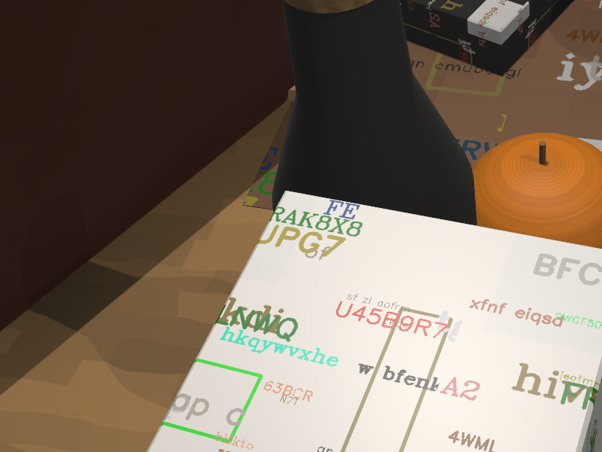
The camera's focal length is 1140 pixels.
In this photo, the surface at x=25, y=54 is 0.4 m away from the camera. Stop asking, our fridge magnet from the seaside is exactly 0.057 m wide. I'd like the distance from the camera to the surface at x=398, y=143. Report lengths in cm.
Depth: 30.3 cm.

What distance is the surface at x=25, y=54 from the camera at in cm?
According to the information above, 40 cm.

